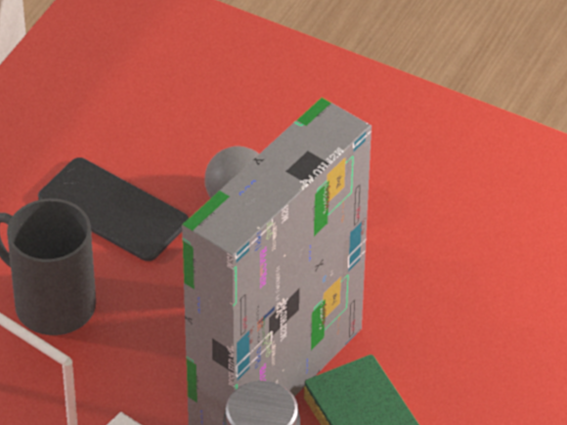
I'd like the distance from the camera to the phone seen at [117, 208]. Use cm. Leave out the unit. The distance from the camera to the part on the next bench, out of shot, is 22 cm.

262

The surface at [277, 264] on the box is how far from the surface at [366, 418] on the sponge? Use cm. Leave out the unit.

21

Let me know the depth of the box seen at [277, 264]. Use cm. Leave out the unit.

229

